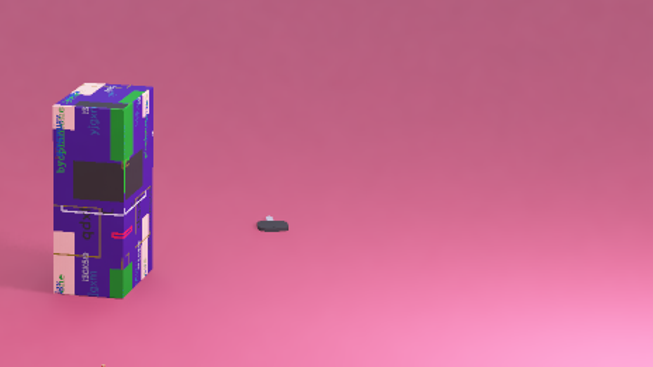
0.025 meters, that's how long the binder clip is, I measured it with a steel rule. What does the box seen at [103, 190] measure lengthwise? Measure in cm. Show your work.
Depth ≈ 242.8 cm
Edges: (103, 85), (103, 297)
Size in the image = 297 - 85 = 212 px
Focal length ≈ 2960 px
Physical size = depth * size in the image / focal length = 242.8 * 212 / 2960 = 17.4 cm
